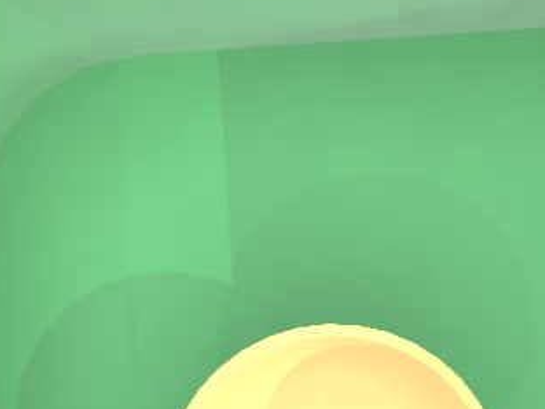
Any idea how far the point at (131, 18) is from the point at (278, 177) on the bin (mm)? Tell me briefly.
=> Looks like 64mm.
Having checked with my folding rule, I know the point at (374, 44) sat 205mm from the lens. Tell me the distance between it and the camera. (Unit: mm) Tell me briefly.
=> 205mm.
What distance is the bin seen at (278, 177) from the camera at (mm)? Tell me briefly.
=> 206mm.
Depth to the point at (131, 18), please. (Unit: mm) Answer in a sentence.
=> The camera is 163mm from the point at (131, 18).
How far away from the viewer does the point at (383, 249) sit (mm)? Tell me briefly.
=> 206mm from the camera.
